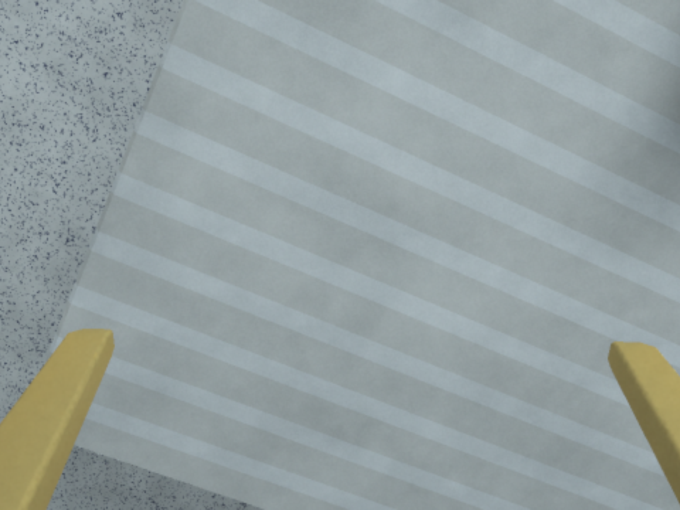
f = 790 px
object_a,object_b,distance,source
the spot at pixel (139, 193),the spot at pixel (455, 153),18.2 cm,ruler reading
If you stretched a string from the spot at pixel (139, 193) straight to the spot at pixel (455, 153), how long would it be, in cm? 18.2 cm
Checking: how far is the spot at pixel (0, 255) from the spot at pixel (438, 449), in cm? 105.6 cm
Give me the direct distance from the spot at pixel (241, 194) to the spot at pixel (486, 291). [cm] 16.2 cm
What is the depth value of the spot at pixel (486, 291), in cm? 49.1 cm
